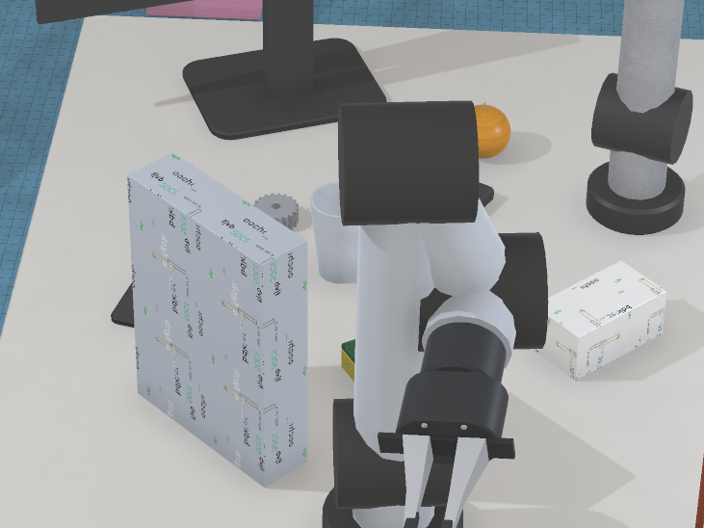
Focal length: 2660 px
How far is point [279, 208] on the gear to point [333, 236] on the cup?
0.14 metres

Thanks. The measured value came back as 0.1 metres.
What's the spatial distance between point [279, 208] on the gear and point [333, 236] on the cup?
0.1 metres

